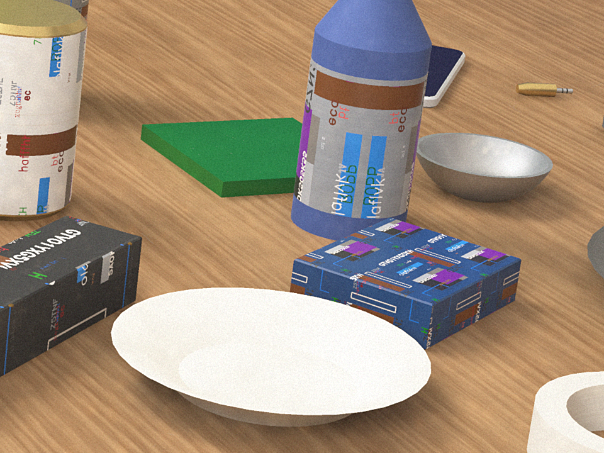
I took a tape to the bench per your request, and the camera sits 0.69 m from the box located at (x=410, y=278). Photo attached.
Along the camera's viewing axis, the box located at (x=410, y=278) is 0.69 m out.
